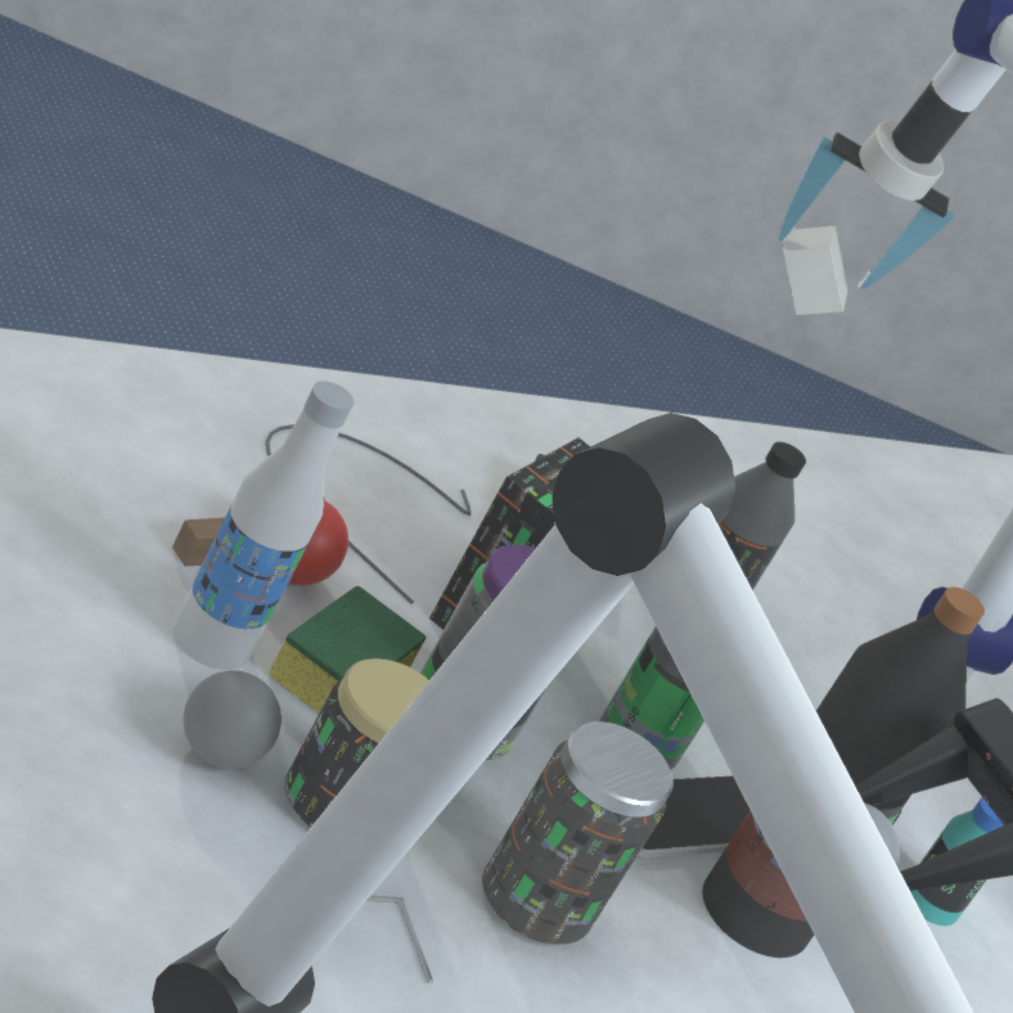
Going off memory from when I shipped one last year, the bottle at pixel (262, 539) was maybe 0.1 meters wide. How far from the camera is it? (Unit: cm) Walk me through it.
True size ≈ 5.9 cm
Edges: (232, 505), (308, 543)
Apparent size = sqrt((308 - 232)^2 + (543 - 505)^2) = 85 px
Focal length ≈ 2960 px
Distance from the camera = focal length * true size / apparent size = 2960 * 5.9 / 85 = 205.5 cm
